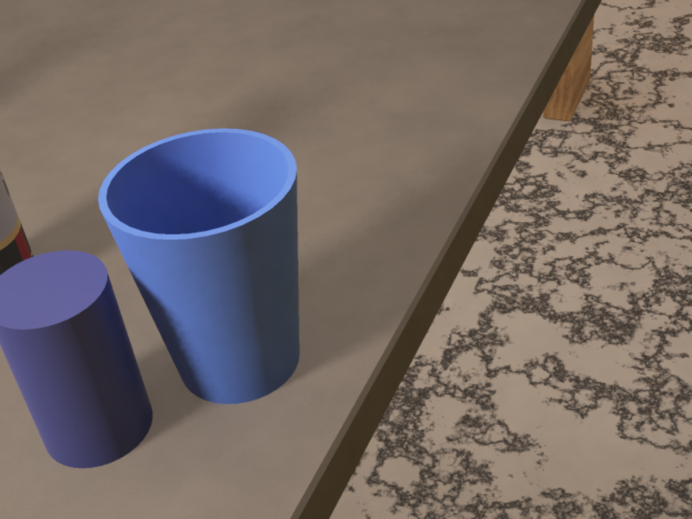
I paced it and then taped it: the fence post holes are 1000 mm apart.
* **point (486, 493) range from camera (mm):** 1167
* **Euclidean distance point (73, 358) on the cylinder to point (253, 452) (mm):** 80
